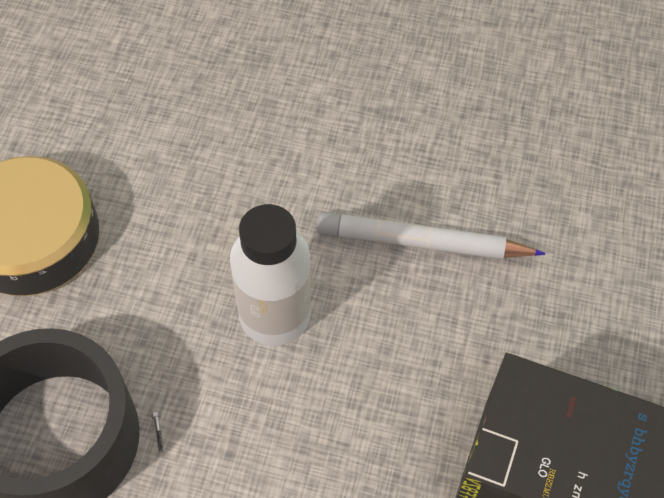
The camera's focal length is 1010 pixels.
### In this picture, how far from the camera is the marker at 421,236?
628 millimetres

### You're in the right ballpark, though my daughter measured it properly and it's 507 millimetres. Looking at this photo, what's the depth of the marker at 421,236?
507 millimetres

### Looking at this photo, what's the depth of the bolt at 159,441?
461 millimetres

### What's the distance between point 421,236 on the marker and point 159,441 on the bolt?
162 millimetres

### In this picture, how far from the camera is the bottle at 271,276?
435 millimetres

